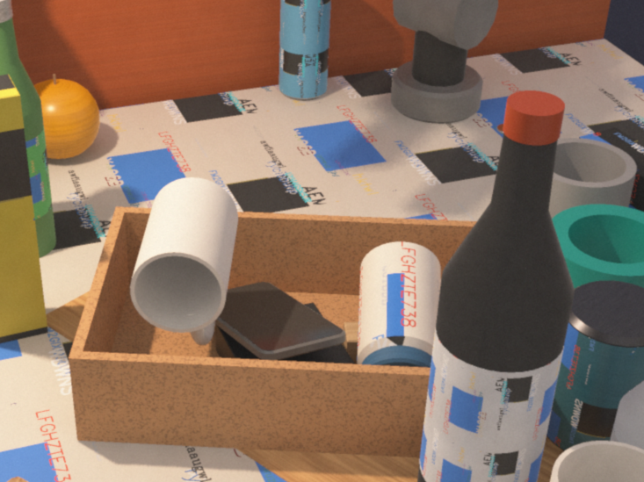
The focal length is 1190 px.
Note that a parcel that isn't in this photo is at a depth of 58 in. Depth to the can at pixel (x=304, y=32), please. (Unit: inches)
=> 49.9
